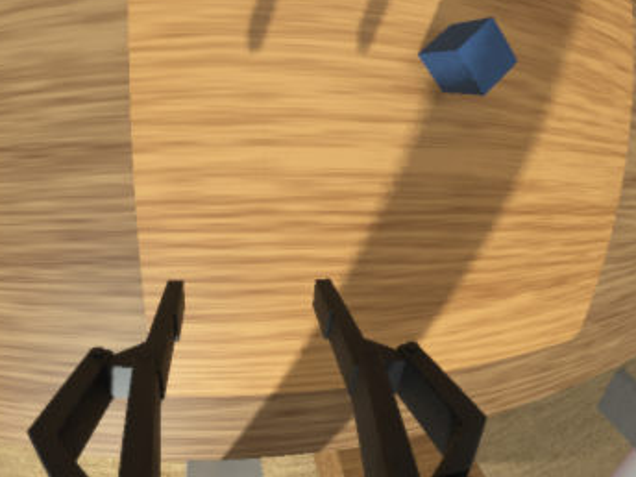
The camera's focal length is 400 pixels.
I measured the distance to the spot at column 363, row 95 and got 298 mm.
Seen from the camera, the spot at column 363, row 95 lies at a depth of 298 mm.
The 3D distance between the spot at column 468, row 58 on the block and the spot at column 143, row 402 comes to 275 mm.
